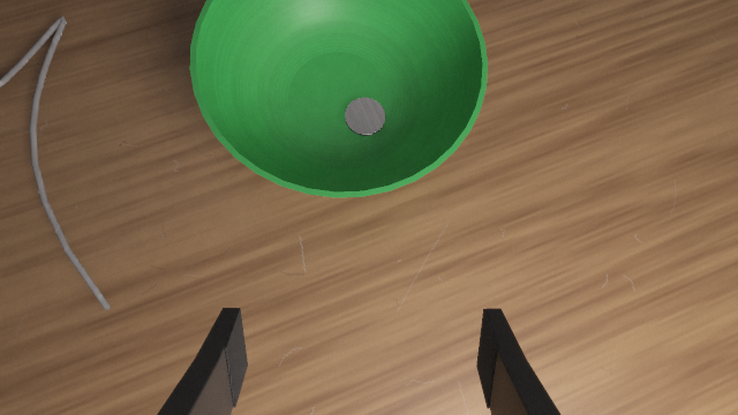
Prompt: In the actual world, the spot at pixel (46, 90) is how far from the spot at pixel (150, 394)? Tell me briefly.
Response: Roughly 0.193 m.

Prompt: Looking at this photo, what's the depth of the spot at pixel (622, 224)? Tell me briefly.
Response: The depth is 0.327 m.

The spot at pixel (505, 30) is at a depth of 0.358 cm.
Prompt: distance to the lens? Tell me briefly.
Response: 0.358 cm can't be right. It looks like about 0.358 m.

